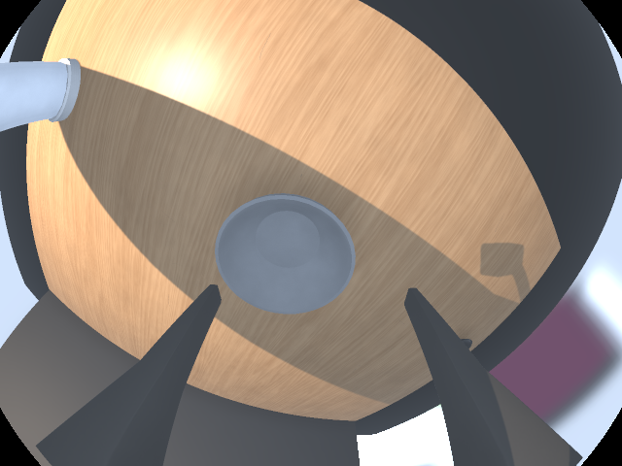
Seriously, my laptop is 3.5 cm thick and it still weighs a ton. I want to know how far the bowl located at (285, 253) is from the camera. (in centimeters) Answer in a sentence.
The bowl located at (285, 253) has a depth from the camera of 22.4 cm.
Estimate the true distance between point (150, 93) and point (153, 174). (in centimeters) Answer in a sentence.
Point (150, 93) and point (153, 174) are 8.5 cm apart.
